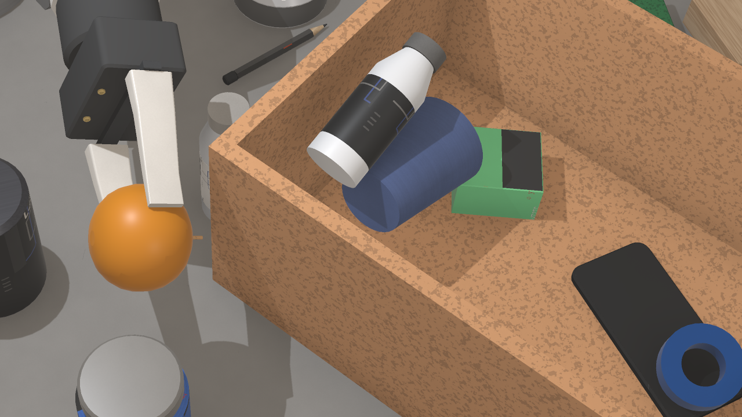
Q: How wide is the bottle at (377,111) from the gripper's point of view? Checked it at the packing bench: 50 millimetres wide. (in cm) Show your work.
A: Real size = 5.0 cm (your figure)
No estimate is needed, so the answer is 5.0 cm.
